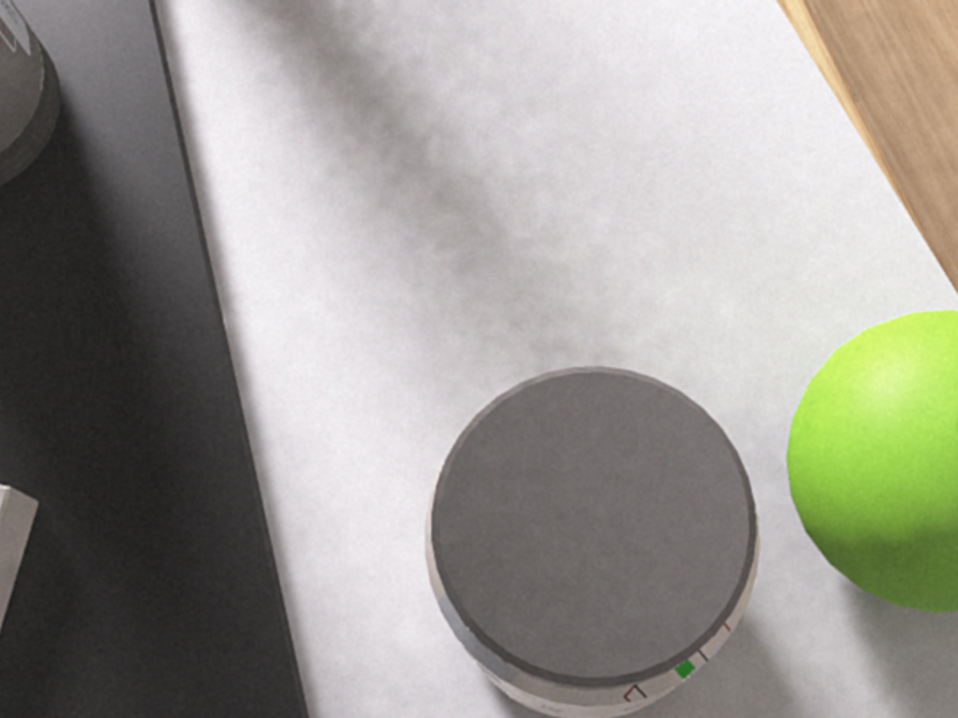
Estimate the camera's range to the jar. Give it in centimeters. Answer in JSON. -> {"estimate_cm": 30.9}
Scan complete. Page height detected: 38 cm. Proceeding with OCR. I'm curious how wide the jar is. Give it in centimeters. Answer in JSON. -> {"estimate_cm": 7.7}
